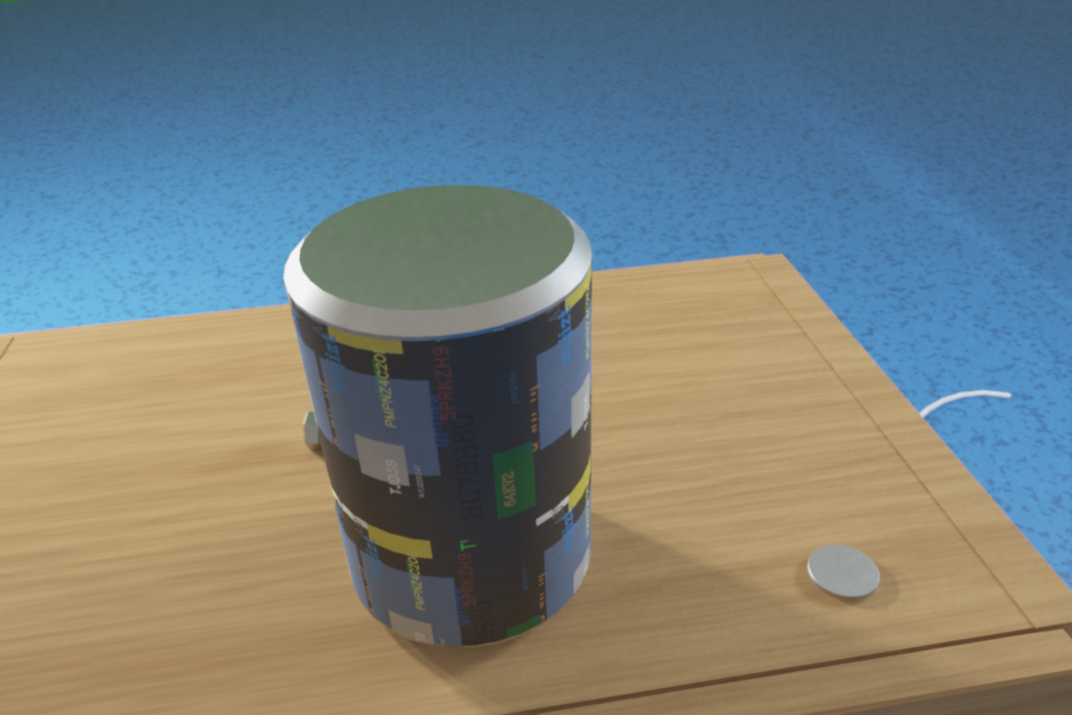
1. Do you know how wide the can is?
roughly 7 cm
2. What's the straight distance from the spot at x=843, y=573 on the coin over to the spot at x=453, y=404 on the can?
roughly 14 cm
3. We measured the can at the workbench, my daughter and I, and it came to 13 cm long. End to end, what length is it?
13 cm
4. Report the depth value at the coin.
roughly 27 cm
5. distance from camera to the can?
roughly 20 cm
